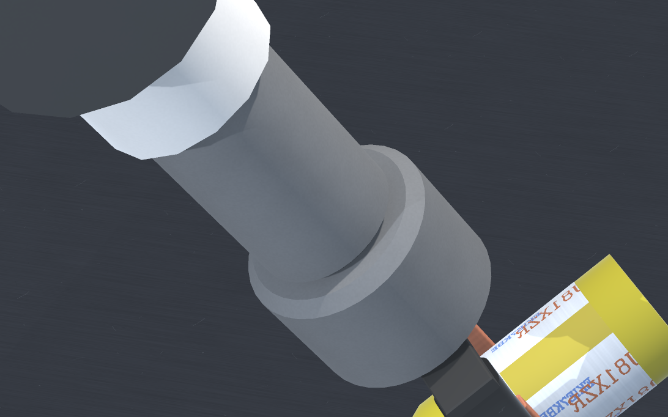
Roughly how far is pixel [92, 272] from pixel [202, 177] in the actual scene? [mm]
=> 1413 mm.
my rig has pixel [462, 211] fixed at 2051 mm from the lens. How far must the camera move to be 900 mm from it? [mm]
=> 1151 mm.
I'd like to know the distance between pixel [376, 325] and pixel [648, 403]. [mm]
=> 1256 mm.
